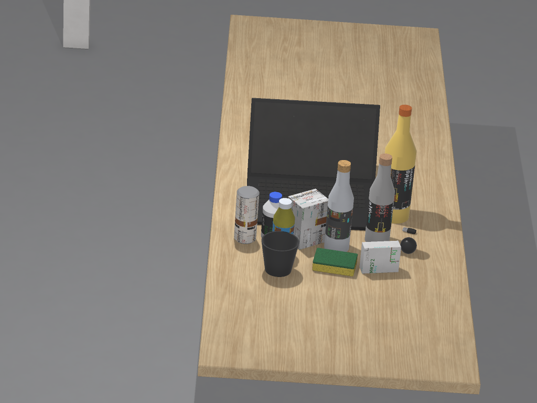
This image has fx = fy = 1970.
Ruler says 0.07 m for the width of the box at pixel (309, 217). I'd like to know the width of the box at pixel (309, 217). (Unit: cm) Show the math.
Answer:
Physical span = 7.0 cm, as given
Answer: 7.0 cm
